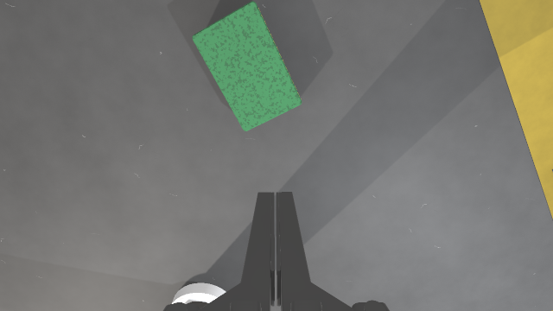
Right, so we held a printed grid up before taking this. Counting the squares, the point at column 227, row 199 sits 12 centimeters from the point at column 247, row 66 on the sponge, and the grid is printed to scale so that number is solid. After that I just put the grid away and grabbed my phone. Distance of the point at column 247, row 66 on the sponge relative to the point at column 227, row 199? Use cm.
I'll go with the given 12 centimetres.
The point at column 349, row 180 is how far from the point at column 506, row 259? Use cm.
18 centimetres
